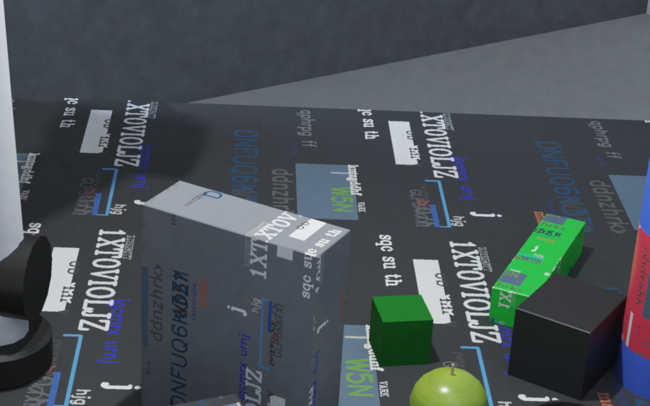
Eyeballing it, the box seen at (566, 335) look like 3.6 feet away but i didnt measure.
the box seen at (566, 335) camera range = 4.5 feet
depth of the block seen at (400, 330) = 4.6 feet
